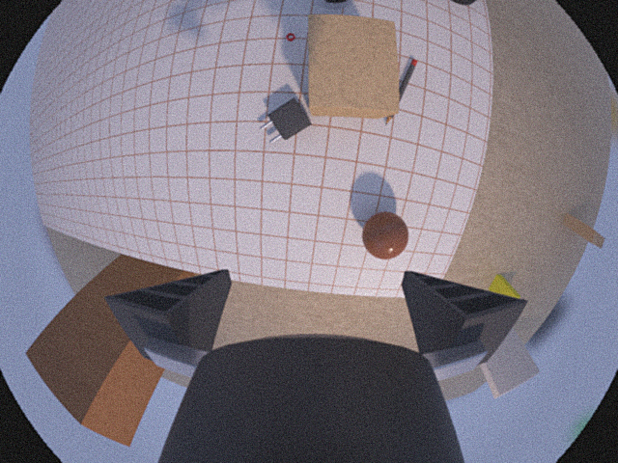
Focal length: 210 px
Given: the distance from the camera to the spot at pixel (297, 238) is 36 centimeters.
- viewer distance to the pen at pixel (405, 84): 23.3 centimeters
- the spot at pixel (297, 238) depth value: 36 centimeters
